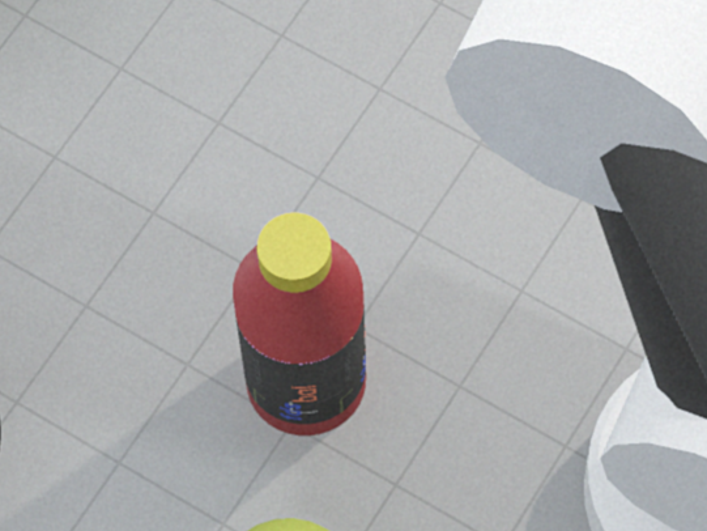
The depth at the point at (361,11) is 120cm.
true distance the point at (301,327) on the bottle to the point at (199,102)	20cm
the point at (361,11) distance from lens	120cm
